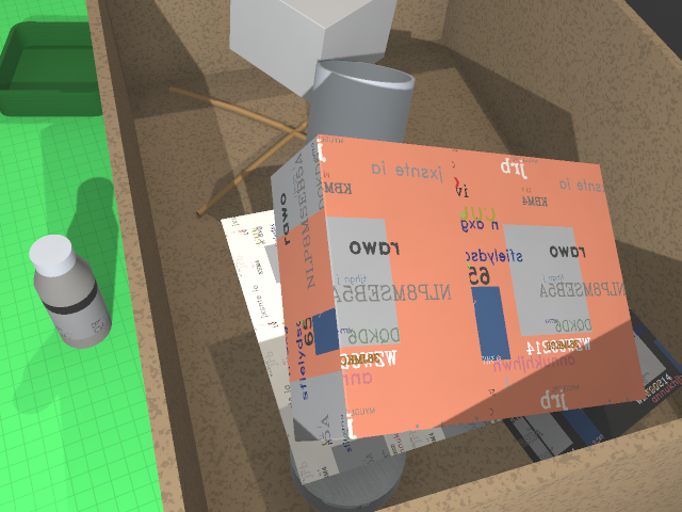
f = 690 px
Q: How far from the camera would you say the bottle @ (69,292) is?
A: 20.6 inches.
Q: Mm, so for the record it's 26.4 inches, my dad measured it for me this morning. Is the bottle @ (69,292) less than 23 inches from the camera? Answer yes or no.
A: No.
